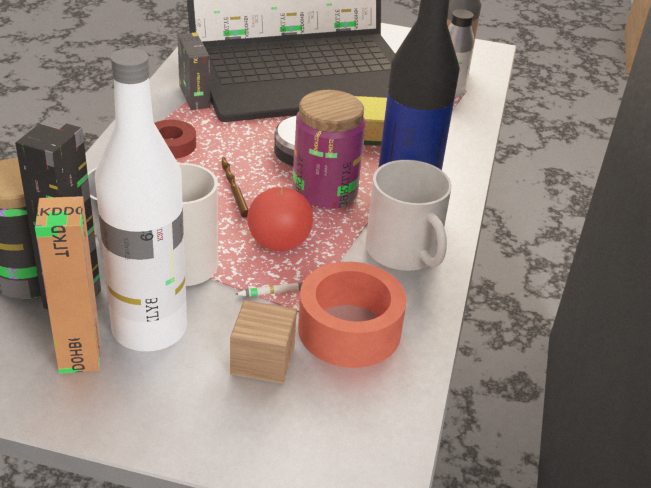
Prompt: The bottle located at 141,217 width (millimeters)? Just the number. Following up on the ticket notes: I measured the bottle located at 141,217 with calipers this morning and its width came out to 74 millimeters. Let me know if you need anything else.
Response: 74

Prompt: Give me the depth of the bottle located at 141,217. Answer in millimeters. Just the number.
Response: 796

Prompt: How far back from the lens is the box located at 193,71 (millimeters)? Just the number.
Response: 1220

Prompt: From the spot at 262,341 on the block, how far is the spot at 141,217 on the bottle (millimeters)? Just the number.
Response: 161

